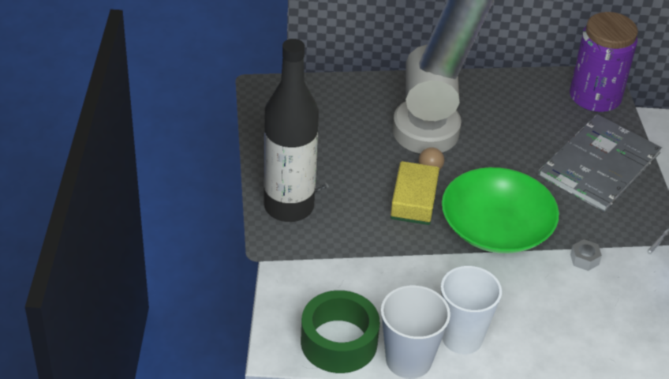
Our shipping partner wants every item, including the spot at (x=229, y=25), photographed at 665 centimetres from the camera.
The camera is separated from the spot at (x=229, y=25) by 322 centimetres.
